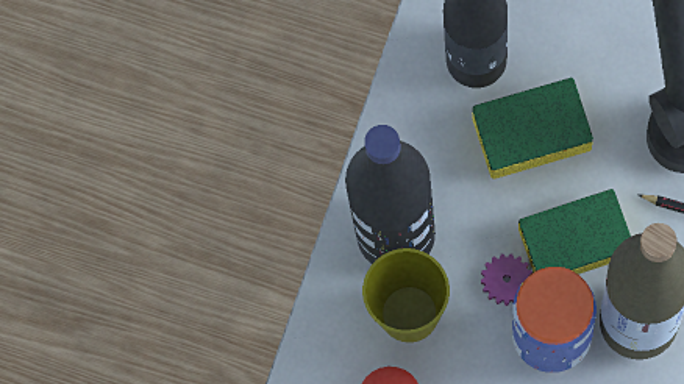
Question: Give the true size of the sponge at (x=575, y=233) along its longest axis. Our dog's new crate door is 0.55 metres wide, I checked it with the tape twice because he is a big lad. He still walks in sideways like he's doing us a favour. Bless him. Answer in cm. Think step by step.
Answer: Depth ≈ 239.7 cm
Edge pixels: (526, 254), (625, 220)
Size in pixels = √((625 - 526)² + (254 - 220)²) = 105 px
Focal length ≈ 2520 px
Real size = depth × size in pixels / focal length = 239.7 × 105 / 2520 = 10.0 cm
